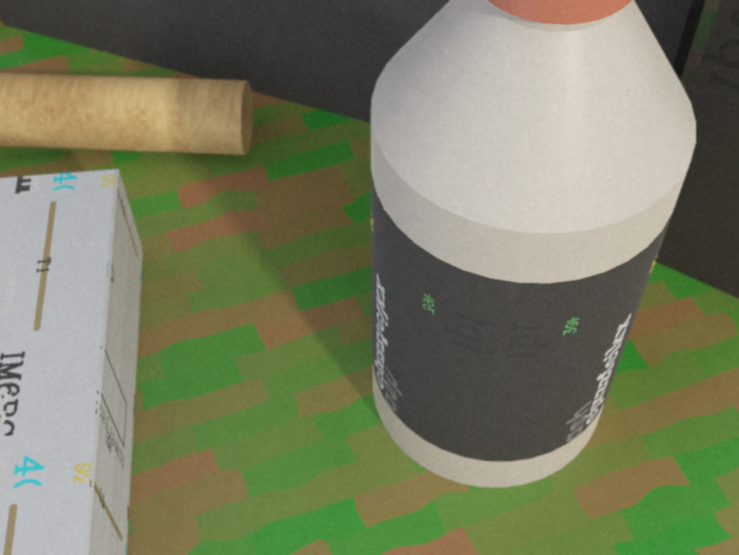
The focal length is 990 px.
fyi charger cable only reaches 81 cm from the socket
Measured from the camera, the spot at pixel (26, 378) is 24 cm away.
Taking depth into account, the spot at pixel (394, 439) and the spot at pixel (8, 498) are 10 cm apart.
